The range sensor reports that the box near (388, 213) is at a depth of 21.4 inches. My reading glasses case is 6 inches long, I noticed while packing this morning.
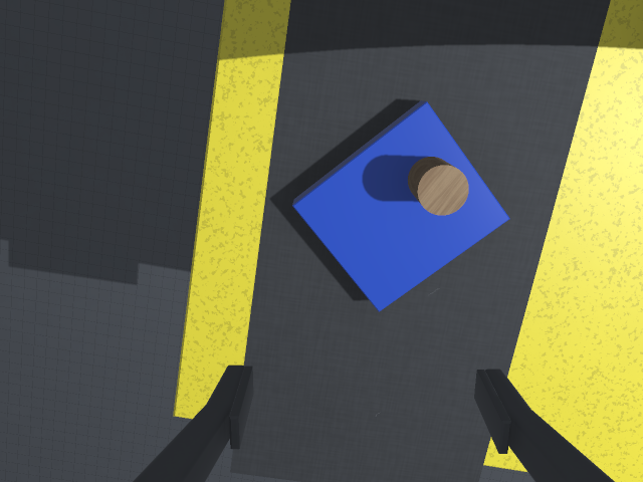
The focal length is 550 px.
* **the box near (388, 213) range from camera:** 21.4 inches
